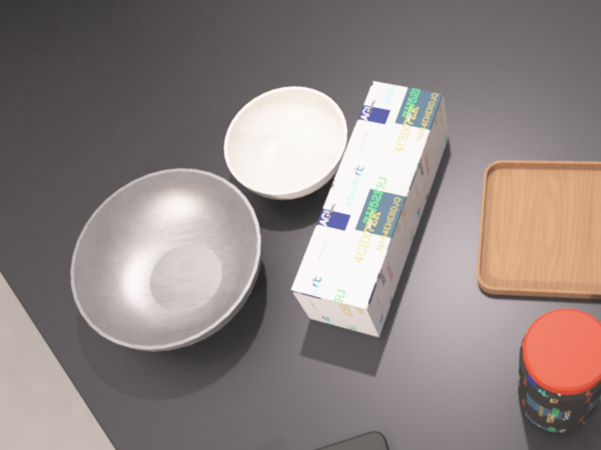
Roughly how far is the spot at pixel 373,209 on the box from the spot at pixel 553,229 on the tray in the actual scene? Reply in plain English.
17 cm or so.
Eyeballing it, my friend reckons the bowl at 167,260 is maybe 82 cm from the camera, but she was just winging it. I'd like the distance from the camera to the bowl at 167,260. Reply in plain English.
Roughly 77.7 cm.
